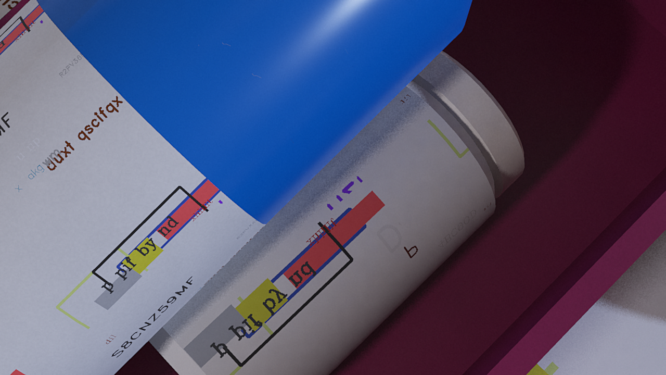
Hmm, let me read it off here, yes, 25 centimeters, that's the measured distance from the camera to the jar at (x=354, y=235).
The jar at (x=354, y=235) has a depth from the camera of 25 centimeters.
